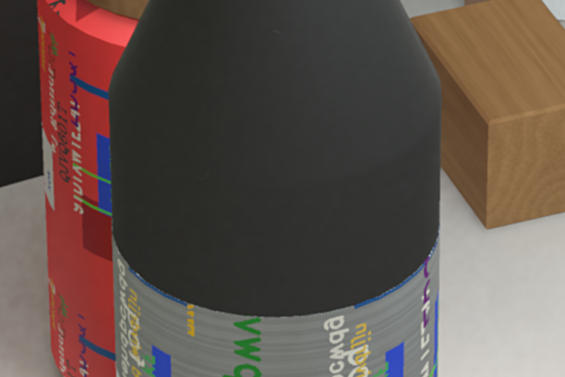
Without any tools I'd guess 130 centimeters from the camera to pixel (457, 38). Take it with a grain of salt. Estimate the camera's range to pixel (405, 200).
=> 115 centimeters
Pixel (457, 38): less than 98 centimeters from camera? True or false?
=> false
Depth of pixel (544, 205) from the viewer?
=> 144 centimeters
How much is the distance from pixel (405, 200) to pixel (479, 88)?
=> 29 centimeters
